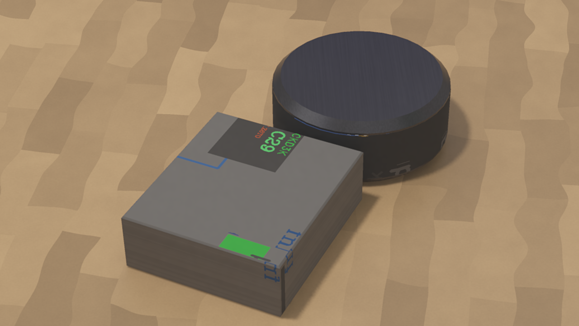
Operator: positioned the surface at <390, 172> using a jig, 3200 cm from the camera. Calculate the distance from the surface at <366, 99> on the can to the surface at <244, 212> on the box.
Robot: about 9.1 cm
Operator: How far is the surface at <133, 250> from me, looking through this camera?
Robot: about 55.7 cm
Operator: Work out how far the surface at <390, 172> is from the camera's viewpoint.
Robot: 3200 cm can't be right. It looks like about 60.3 cm.
